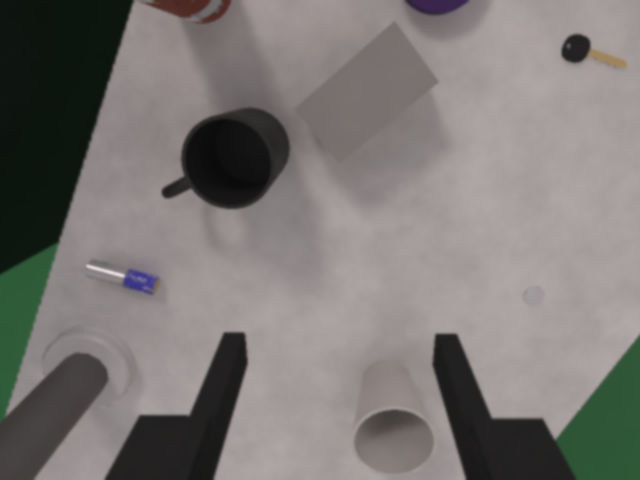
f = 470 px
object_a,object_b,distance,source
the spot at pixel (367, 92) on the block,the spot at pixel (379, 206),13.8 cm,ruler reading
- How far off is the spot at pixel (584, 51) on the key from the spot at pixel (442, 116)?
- 14.7 cm
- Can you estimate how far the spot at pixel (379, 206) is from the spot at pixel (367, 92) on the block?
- 13.8 cm
